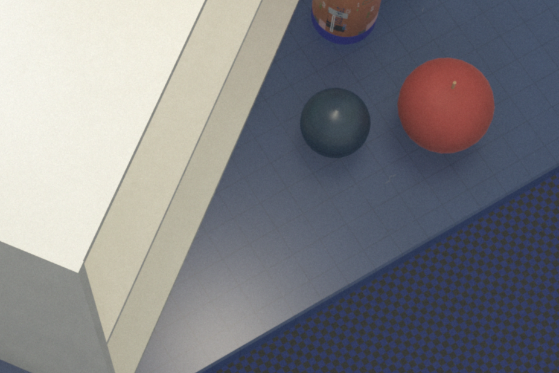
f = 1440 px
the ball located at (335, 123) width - 5.6 centimetres
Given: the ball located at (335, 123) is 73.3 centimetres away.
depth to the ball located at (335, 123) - 73.3 centimetres
